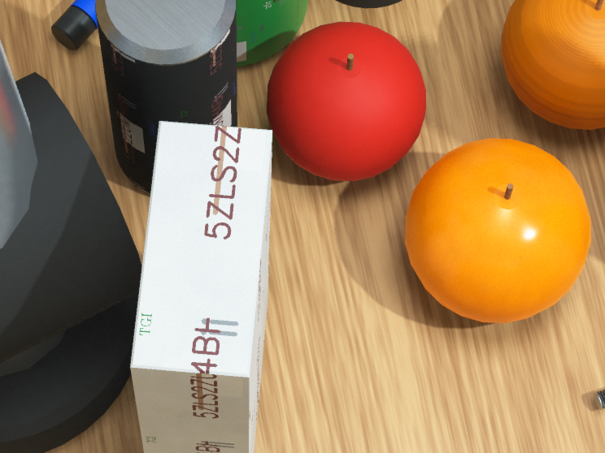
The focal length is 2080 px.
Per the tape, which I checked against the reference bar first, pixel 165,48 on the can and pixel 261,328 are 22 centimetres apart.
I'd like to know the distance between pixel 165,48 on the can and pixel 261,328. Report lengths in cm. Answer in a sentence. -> It comes to 22 centimetres.
